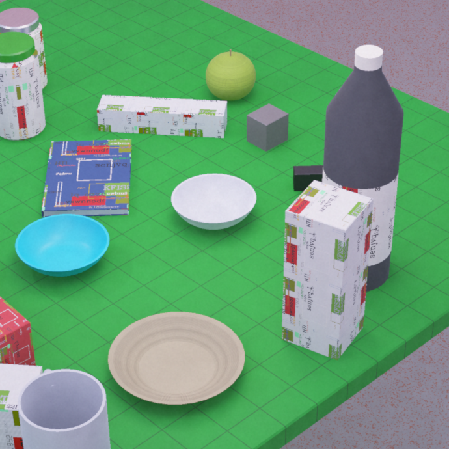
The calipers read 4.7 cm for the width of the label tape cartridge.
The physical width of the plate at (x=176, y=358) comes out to 16 cm.
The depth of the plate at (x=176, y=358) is 150 cm.
